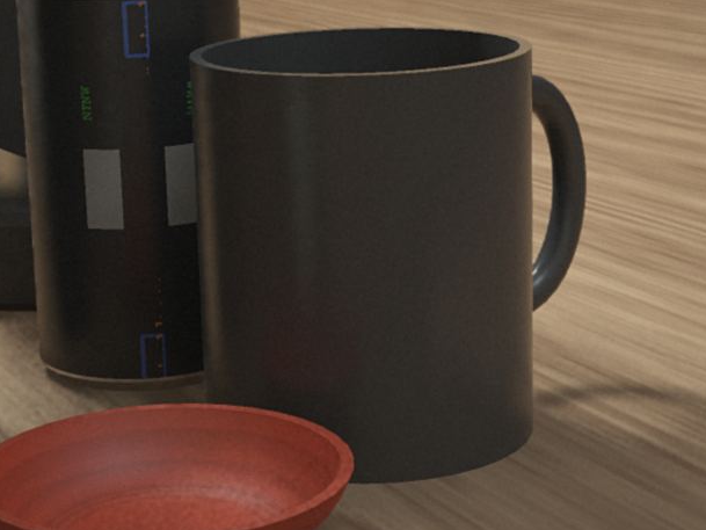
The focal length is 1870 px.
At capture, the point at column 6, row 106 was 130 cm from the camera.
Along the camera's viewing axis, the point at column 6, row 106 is 130 cm out.
